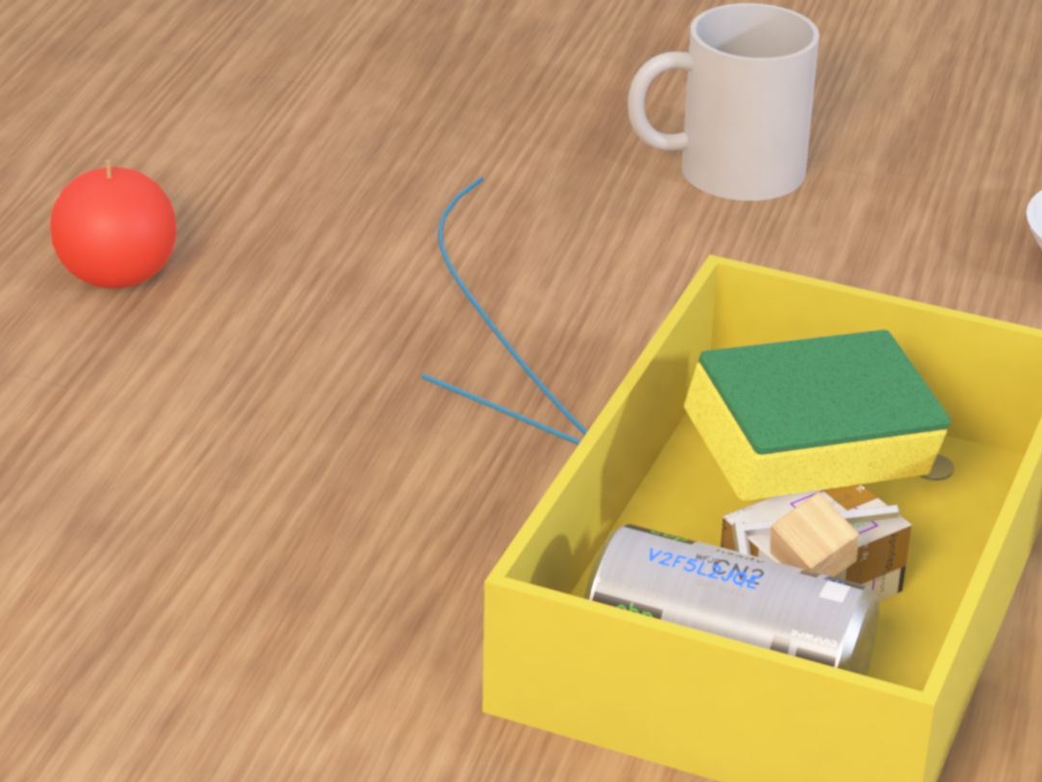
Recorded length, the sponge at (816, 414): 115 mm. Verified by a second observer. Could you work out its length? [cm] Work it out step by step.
Physical span = 11.5 cm (given)
There's nothing to calculate: the length is 11.5 cm.
